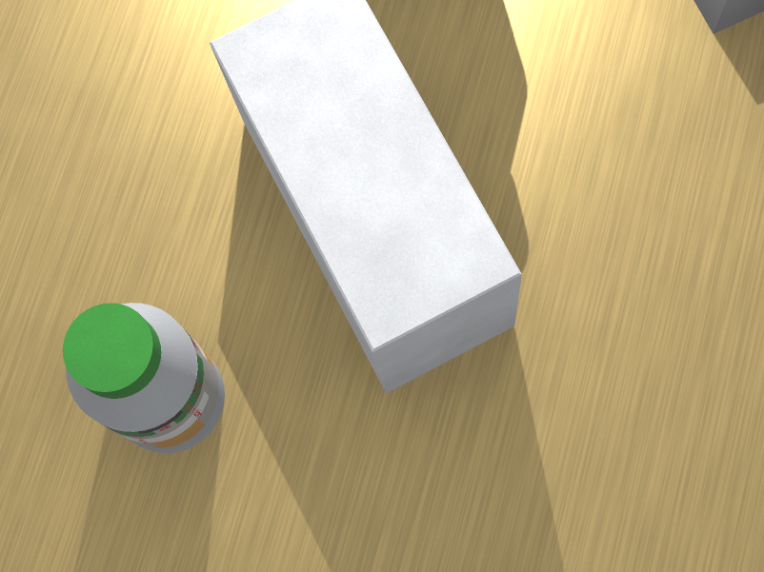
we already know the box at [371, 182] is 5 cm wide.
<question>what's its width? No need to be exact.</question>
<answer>5 cm</answer>
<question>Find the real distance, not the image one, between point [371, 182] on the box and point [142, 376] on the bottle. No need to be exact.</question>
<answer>9 cm</answer>
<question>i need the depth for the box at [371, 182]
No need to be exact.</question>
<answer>40 cm</answer>
